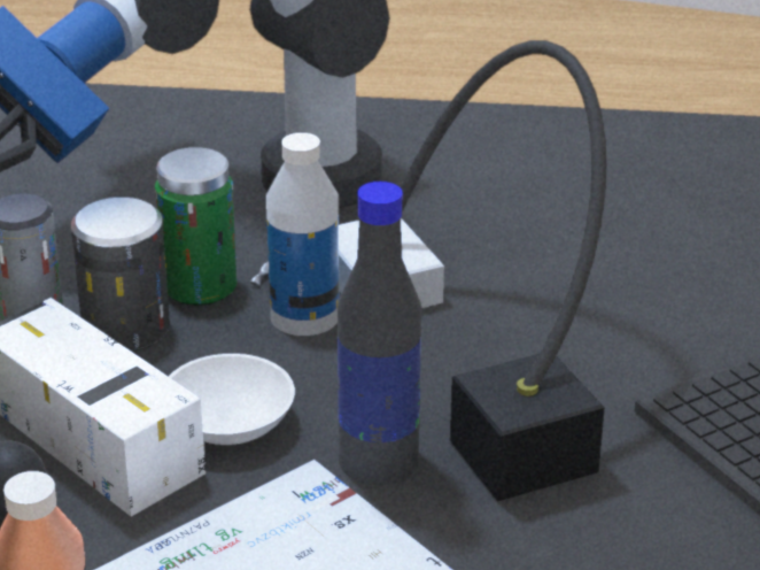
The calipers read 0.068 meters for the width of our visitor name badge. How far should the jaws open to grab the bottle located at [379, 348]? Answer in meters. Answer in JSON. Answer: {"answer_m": 0.058}
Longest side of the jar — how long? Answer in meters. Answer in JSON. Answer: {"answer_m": 0.134}
